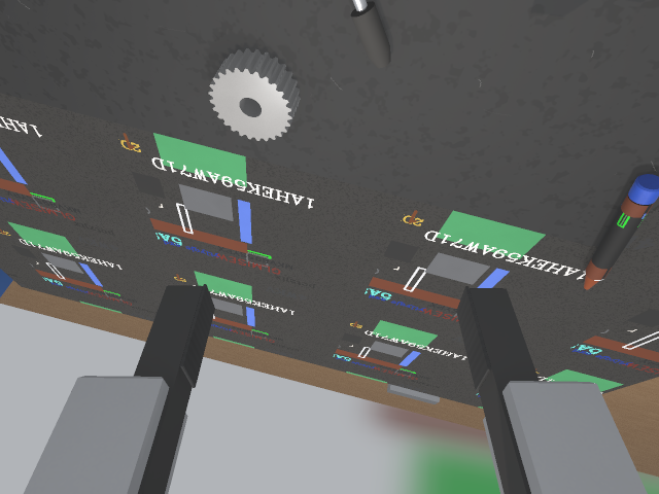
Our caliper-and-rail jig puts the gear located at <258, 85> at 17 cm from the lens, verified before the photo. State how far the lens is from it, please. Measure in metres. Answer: 0.17 metres
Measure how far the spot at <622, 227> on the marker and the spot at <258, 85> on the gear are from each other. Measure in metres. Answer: 0.183 metres
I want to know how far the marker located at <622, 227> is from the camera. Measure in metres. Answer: 0.197 metres
